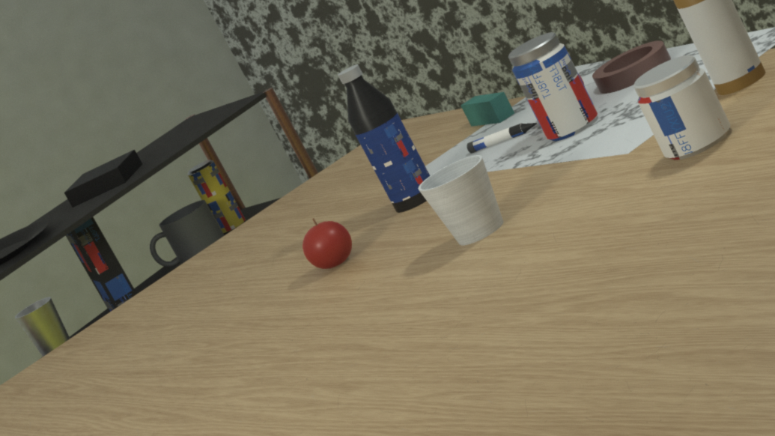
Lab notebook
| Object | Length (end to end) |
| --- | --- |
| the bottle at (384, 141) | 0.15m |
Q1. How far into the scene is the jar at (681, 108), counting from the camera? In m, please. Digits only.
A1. 1.56

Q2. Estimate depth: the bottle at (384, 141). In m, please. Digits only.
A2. 1.85

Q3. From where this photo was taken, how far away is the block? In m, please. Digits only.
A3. 2.04

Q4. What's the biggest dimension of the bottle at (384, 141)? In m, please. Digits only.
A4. 0.15

